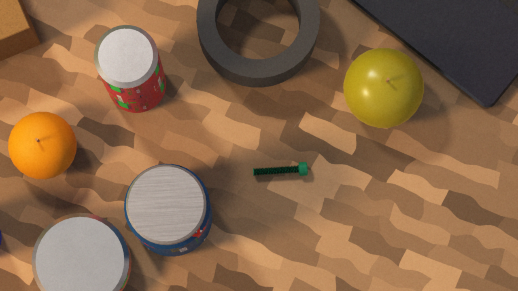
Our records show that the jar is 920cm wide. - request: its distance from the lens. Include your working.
920cm can't be right, so I'll go by the picture.
Physical size ~ 7.2 cm
Edges: (128, 223), (209, 196)
Size in the image = sqrt((209 - 128)**2 + (223 - 196)**2) = 85 px
Focal length ~ 1510 px
Distance from the camera = focal length * physical size / size in the image = 1510 * 7.2 / 85 = 127.9 cm
